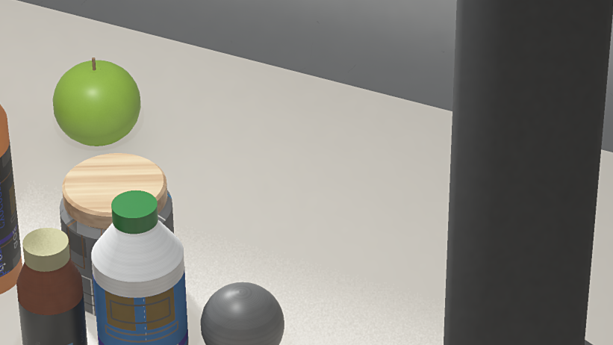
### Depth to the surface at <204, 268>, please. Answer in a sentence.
It's roughly 1.74 m from the lens.

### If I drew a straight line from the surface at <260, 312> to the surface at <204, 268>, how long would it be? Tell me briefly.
Looks like 0.13 m.

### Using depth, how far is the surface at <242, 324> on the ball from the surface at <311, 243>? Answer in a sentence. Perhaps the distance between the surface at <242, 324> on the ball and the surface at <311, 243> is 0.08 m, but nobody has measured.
I'd say 0.16 m.

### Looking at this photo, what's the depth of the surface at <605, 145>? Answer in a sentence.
The surface at <605, 145> sits about 1.94 m away.

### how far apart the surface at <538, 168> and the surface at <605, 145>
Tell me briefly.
About 0.67 m, straight-line.

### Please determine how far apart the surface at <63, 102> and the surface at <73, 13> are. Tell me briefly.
About 0.29 m apart.

